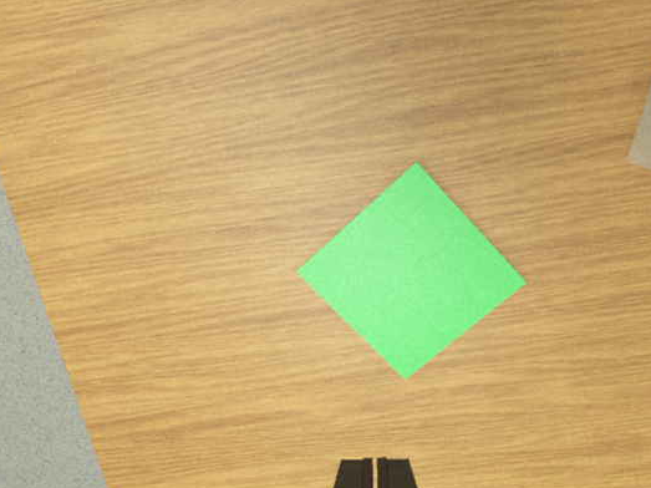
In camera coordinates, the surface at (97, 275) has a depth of 11.4 inches.
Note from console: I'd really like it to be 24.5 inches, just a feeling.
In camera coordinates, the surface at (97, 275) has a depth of 11.4 inches.
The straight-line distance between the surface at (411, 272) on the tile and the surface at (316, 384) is 3.3 inches.
